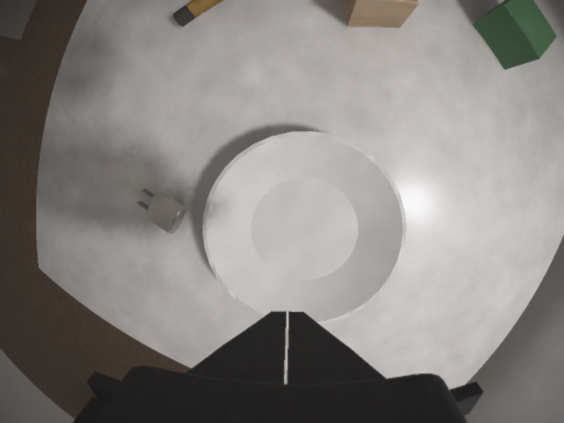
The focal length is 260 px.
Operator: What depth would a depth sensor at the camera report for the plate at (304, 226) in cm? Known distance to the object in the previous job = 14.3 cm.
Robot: 20.5 cm
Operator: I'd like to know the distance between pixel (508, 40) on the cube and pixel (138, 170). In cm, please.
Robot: 35.6 cm
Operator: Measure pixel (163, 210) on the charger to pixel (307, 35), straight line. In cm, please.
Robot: 18.5 cm
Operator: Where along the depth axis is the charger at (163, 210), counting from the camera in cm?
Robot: 19.7 cm
